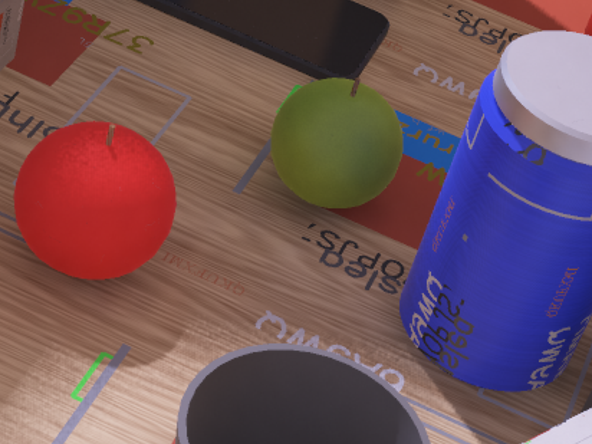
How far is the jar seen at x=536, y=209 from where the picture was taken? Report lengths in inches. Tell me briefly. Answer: Estimated at 28.5 inches.
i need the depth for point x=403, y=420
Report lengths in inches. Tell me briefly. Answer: 24.9 inches.
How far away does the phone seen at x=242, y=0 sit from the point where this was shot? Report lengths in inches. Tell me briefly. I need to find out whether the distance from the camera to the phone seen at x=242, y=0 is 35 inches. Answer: Roughly 38.2 inches from the viewpoint.
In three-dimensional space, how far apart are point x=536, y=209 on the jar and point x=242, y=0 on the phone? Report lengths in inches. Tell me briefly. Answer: It comes to 11.9 inches.
